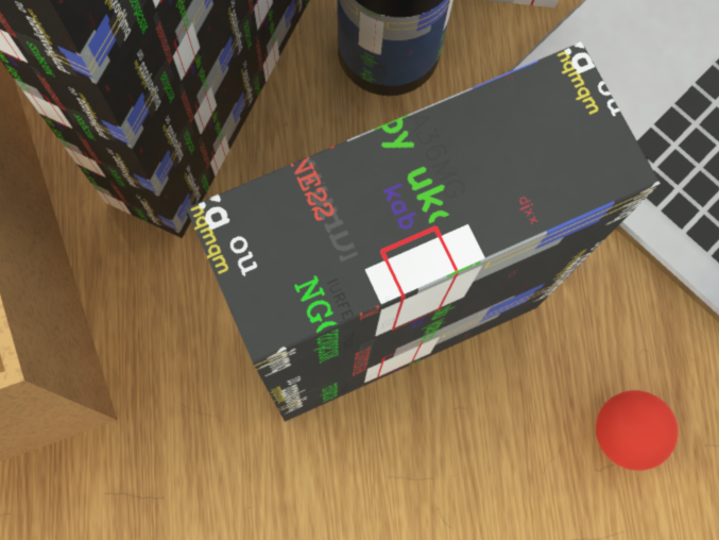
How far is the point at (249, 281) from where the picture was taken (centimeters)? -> Its depth is about 34 cm.
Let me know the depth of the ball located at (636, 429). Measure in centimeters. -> Around 51.2 cm.
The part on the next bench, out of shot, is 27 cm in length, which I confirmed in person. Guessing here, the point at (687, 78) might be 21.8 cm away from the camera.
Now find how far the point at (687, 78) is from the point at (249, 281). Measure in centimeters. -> The distance is about 36.5 cm.
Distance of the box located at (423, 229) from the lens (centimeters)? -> I'd estimate 34.7 cm.
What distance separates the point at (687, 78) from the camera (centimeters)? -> 59.3 cm or so.
